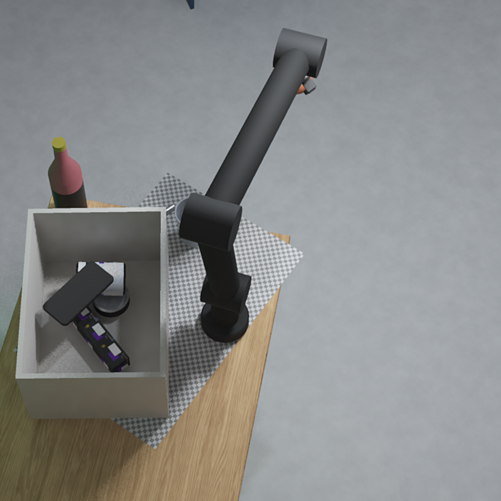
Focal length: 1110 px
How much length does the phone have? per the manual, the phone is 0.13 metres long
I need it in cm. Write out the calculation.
True size ≈ 13.0 cm, as given
There's nothing to calculate: the length is 13.0 cm.
